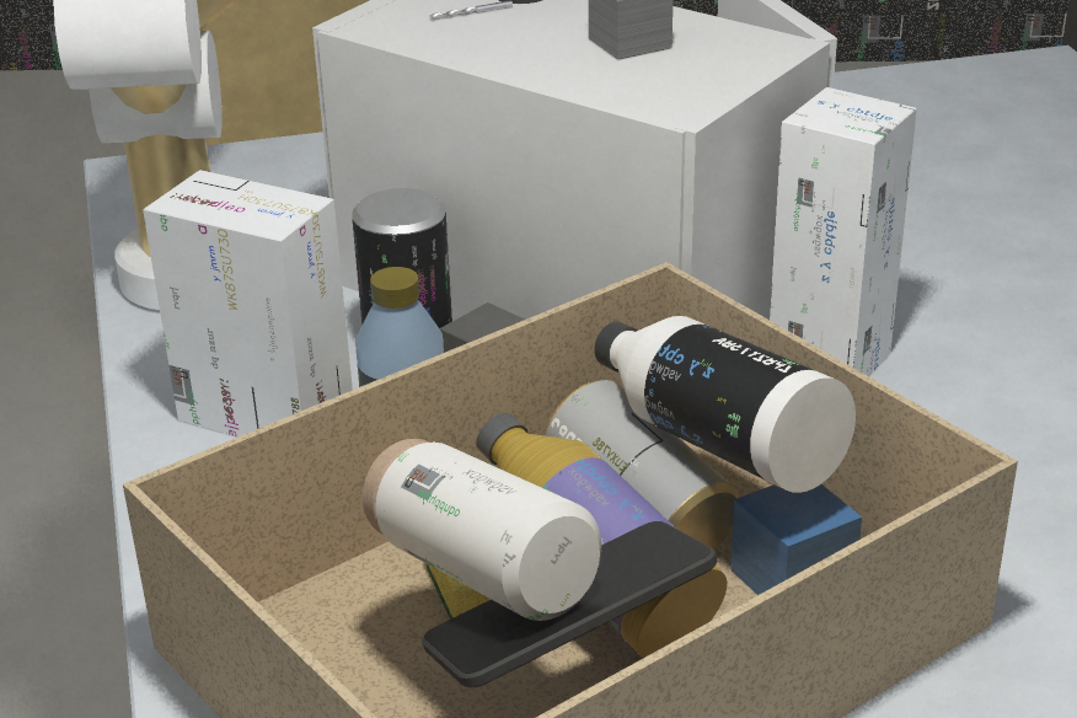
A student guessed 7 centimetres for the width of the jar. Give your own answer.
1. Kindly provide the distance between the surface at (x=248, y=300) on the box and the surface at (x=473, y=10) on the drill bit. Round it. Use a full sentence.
Taking depth into account, the surface at (x=248, y=300) on the box and the surface at (x=473, y=10) on the drill bit are 31 centimetres apart.
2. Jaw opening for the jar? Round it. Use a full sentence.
Edge to edge, the jar spans 6 centimetres.
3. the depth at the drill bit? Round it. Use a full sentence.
The camera sees the drill bit at a depth of 132 centimetres.
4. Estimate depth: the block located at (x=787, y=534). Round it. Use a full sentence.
The distance between the lens and the block located at (x=787, y=534) is 106 centimetres.
